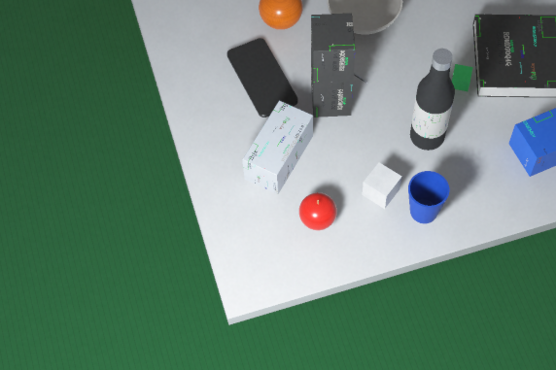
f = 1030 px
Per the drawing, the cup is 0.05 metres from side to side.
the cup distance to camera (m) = 1.31
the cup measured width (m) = 0.05
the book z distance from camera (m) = 1.39
